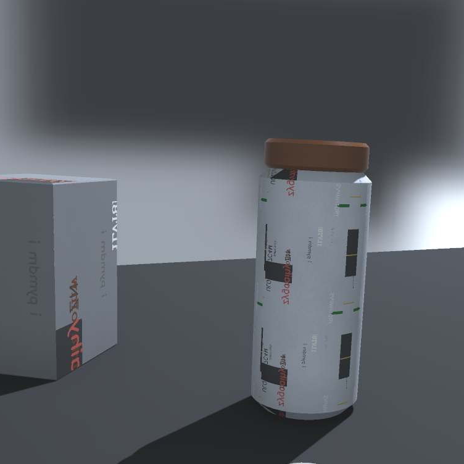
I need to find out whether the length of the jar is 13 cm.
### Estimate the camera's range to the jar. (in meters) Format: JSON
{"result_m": 0.335}

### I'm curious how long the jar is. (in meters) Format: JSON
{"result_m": 0.144}

